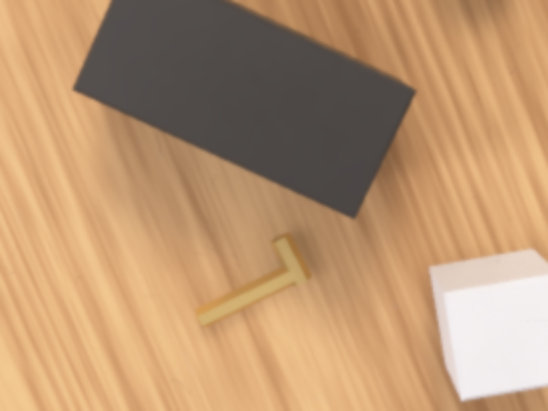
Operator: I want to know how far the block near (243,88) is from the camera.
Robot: about 0.251 meters
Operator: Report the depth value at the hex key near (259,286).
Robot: about 0.301 meters
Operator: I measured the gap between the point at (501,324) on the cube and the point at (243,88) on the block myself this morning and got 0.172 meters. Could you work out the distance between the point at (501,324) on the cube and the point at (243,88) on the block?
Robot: 0.172 meters
